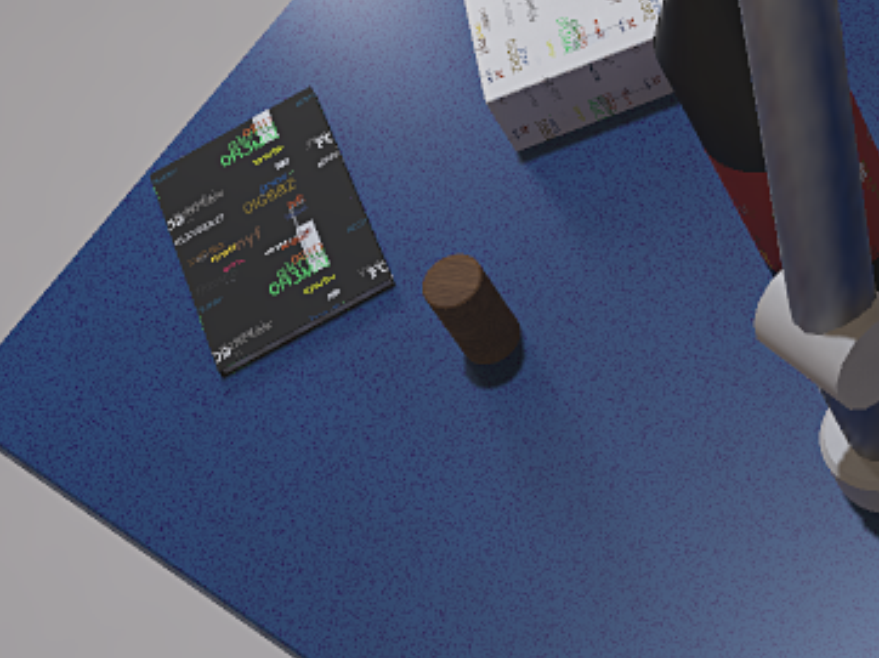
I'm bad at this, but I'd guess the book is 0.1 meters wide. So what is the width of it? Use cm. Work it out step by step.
Depth ≈ 187.9 cm
Endpoints: (183, 267), (357, 194)
Size in the image = √((357 − 183)² + (267 − 194)²) = 189 px
Focal length ≈ 2800 px
Physical size = depth × size in the image / focal length = 187.9 × 189 / 2800 = 12.7 cm
